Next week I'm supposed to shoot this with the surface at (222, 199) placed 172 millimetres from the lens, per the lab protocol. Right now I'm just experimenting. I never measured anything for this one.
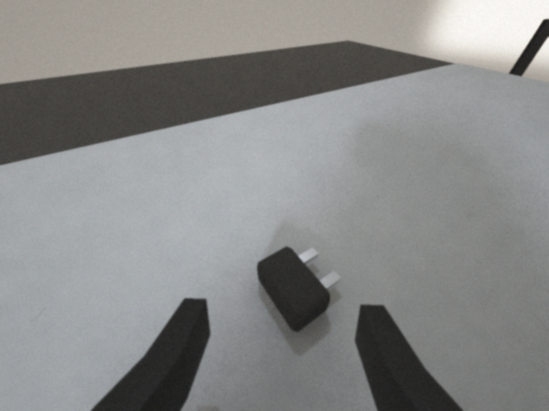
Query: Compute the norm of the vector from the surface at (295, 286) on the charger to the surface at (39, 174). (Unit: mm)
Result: Roughly 306 millimetres.
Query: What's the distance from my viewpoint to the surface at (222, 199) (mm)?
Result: Roughly 220 millimetres.
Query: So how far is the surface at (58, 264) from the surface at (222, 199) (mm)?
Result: Roughly 131 millimetres.
